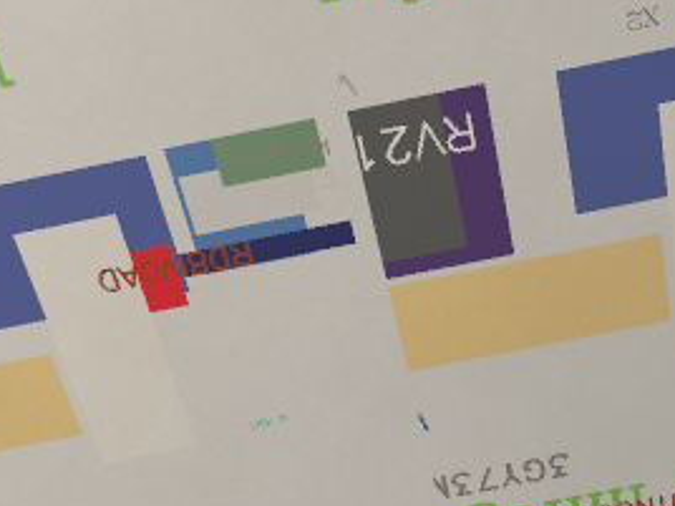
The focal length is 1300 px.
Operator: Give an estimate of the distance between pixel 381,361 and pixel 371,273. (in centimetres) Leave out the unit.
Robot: 1.2
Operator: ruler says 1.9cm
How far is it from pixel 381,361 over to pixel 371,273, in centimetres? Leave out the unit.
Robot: 1.9
